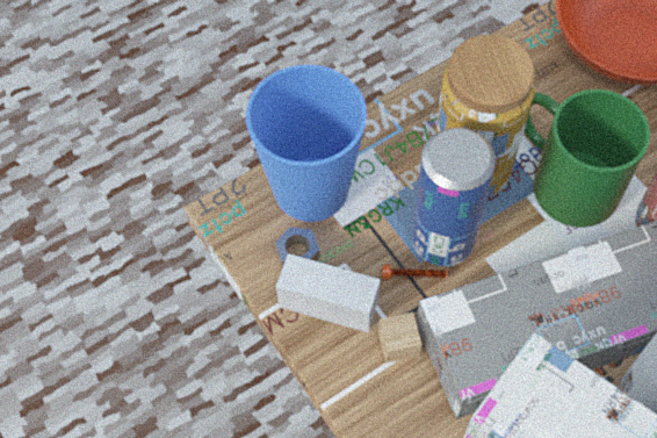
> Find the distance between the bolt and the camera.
81.1 cm.
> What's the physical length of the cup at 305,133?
12.7 cm.
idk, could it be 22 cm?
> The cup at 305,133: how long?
12.7 cm.
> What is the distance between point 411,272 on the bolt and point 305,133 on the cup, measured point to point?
14.8 cm.
